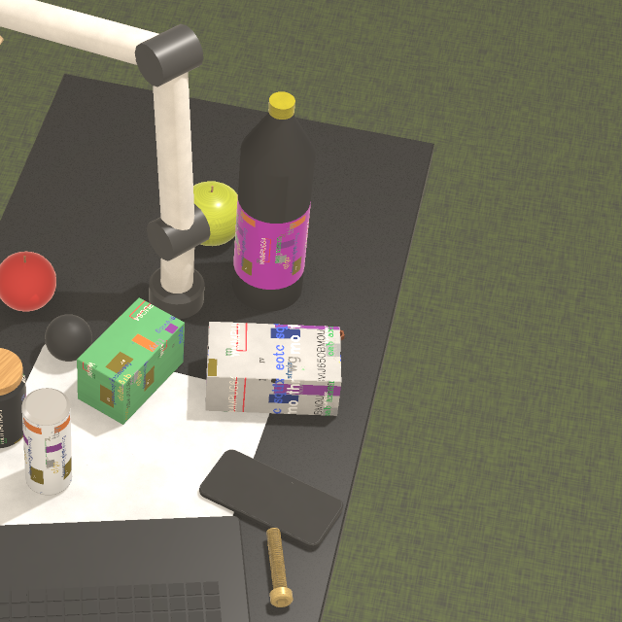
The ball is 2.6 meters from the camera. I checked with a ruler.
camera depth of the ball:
2.6 meters.
